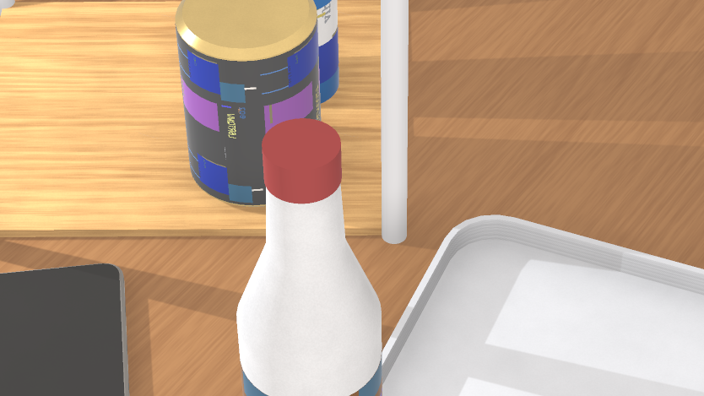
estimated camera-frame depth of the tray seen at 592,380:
89 centimeters.
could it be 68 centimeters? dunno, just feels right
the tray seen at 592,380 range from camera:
89 centimeters.
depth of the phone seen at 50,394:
88.2 centimeters.
